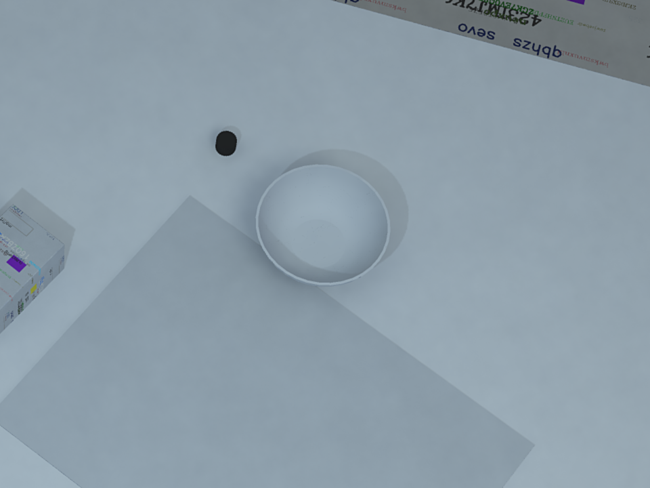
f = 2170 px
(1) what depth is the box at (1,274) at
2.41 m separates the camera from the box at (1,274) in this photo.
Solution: 2.41 m.
